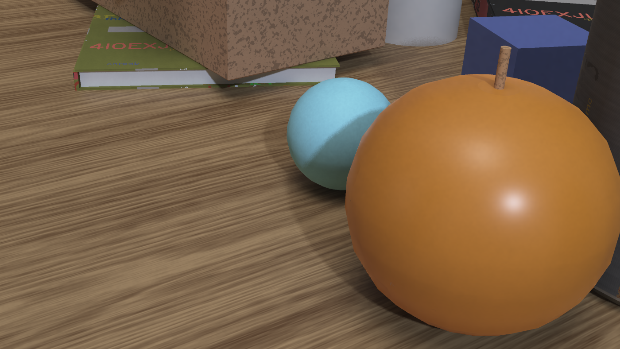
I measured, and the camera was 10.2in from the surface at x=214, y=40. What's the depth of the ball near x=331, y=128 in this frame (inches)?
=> 7.4in
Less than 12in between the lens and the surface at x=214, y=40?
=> yes
